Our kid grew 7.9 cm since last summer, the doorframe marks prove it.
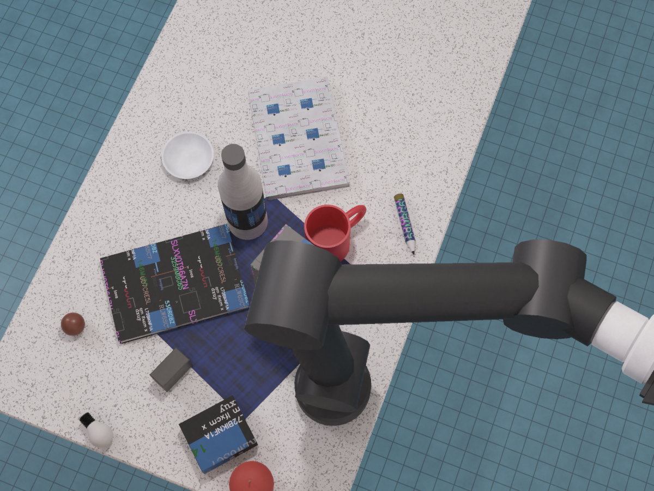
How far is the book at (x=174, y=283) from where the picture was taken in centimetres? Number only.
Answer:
139.8
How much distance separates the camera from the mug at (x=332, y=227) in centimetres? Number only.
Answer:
143.7
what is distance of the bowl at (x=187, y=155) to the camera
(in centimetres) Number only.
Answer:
148
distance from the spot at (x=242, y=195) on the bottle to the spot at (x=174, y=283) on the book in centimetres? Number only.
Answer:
19.5
